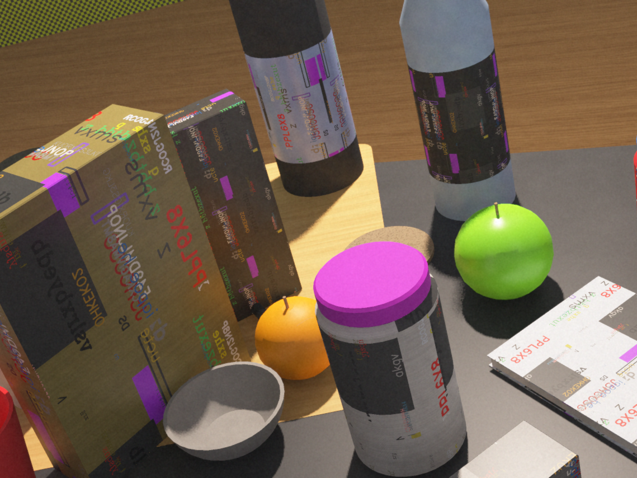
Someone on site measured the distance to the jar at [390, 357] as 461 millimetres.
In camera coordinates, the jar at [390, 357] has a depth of 461 millimetres.
